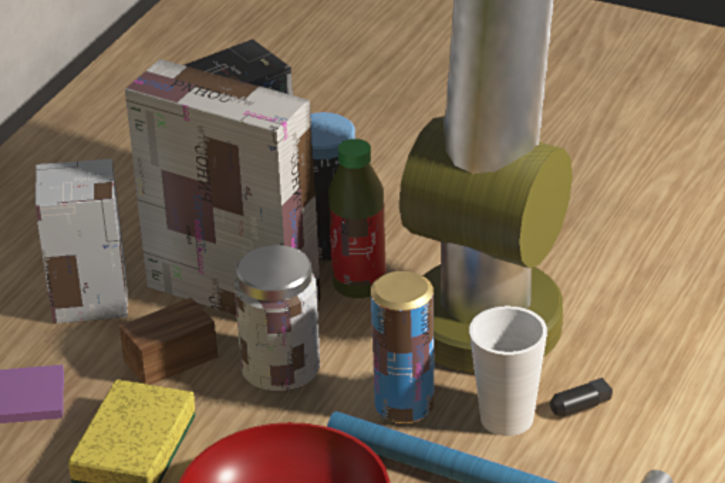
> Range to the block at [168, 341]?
~191 cm.
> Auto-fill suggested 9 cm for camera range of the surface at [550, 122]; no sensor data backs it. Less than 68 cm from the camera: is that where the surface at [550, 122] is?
No.
